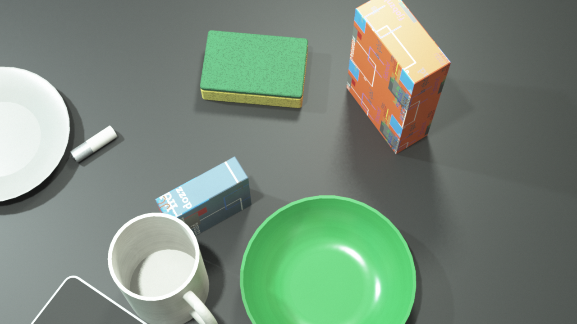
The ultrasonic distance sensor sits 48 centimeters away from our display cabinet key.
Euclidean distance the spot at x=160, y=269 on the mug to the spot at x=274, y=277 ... 11 centimeters
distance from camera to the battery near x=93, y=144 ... 101 centimeters
